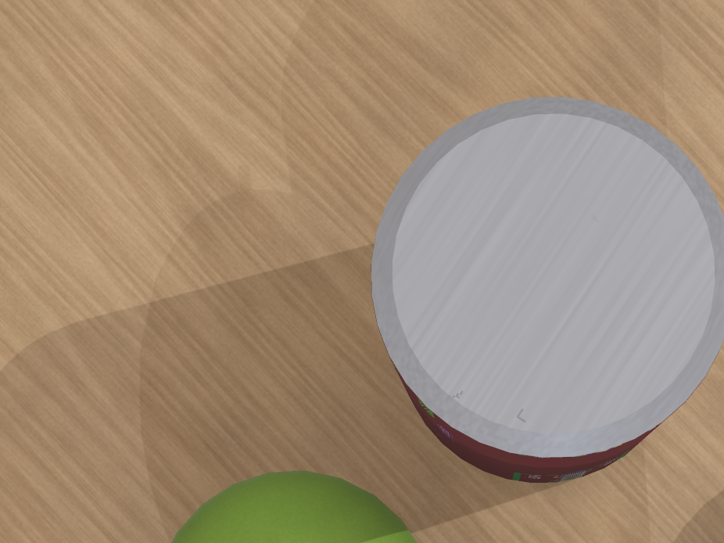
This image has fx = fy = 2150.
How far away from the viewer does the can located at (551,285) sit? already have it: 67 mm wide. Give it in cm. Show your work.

Actual size ~ 6.7 cm (given)
Edge pixels: (412, 400), (688, 158)
Size in the image = sqrt((688 - 412)**2 + (400 - 158)**2) = 367 px
Distance = focal length * actual size / size in the image = 2150 * 6.7 / 367 = 39.3 cm
